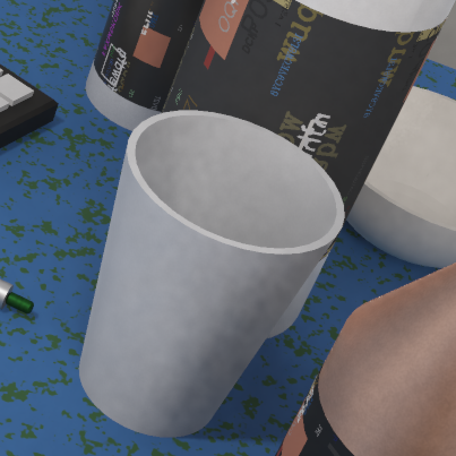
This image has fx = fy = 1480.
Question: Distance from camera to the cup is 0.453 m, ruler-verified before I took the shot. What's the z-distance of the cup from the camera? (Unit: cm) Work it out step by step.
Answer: Depth = 45.3 cm (given)
Answer: 45.3 cm
